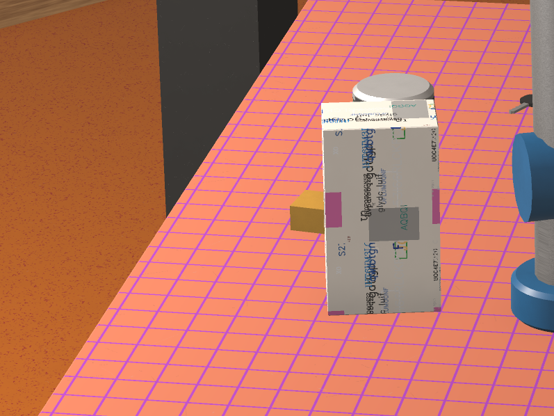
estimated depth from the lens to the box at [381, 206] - 2.86 m.
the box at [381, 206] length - 0.18 m.
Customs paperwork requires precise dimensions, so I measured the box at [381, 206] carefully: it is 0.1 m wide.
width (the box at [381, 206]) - 0.1 m.
